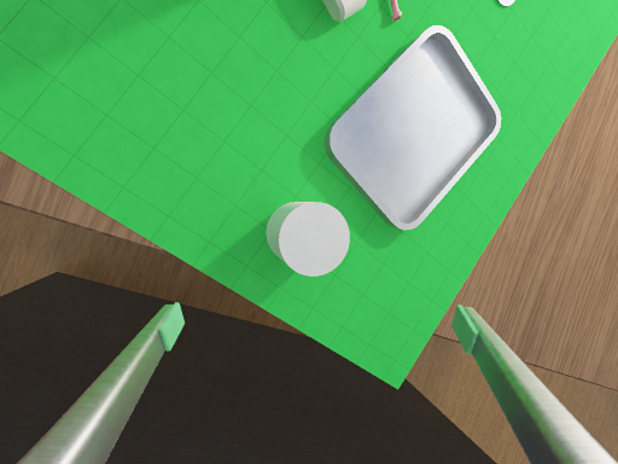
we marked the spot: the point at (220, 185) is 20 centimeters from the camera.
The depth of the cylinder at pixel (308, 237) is 17 centimeters.
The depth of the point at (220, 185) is 20 centimeters.
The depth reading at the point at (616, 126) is 31 centimeters.
